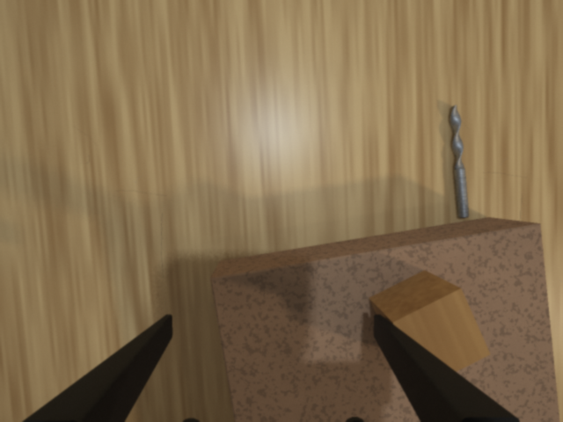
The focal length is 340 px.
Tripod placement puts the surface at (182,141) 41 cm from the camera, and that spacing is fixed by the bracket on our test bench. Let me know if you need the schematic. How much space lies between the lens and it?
41 cm
